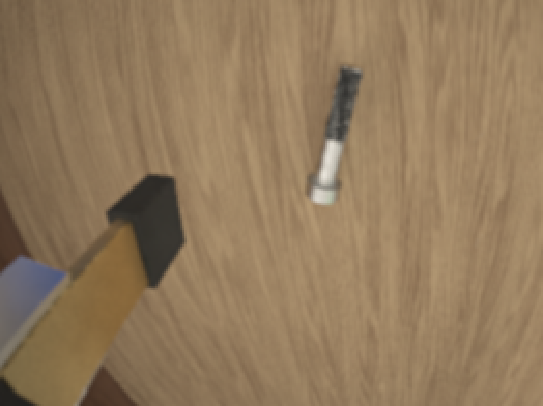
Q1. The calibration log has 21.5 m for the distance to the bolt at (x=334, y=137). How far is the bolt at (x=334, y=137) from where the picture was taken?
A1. I think there's been a mix-up: it looks like 21.5 cm, not 21.5 m.

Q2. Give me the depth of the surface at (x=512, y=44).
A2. 17.2 cm.

